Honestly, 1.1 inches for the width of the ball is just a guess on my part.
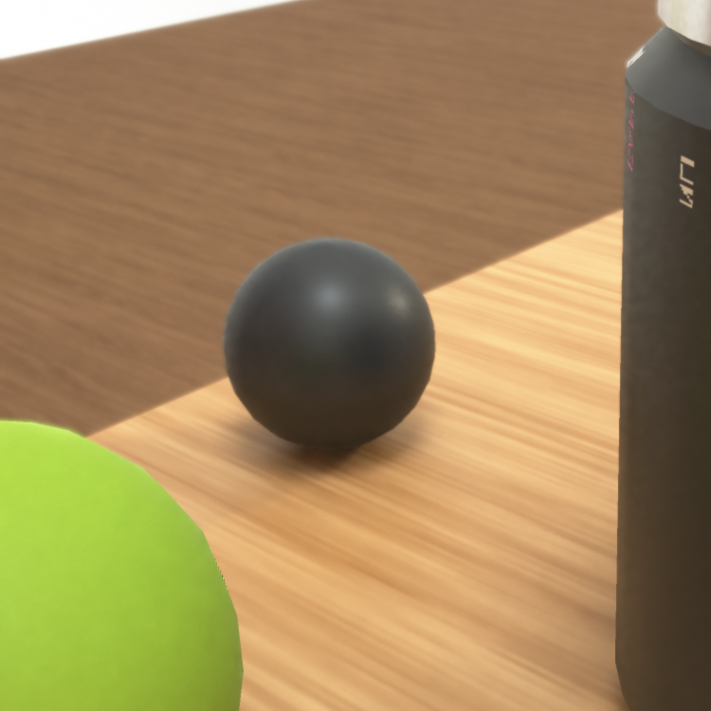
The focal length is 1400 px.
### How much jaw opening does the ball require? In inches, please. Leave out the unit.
1.5

